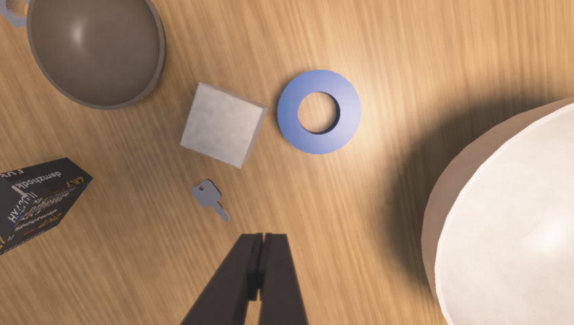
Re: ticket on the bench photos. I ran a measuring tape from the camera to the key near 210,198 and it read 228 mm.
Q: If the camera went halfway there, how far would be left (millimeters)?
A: 114 mm
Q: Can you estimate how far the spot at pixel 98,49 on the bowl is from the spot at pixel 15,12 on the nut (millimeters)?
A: 61 mm
